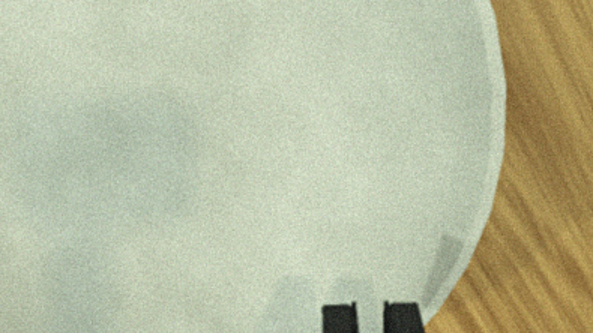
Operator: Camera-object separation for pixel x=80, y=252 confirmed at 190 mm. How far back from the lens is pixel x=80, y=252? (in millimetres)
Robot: 190 mm, as you mentioned.
